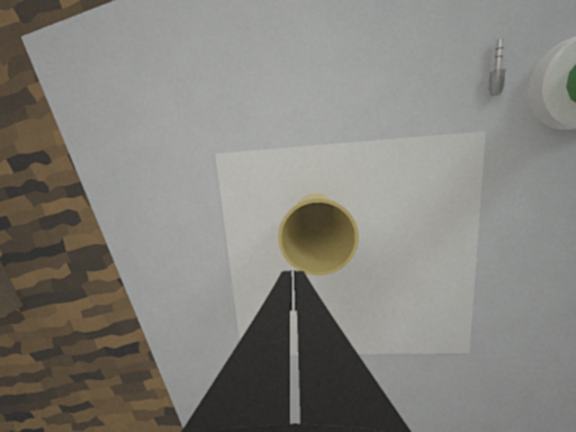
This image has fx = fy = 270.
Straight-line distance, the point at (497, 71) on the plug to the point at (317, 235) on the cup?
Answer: Roughly 9.8in
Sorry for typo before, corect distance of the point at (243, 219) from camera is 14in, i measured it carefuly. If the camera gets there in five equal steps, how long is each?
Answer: 2.8in
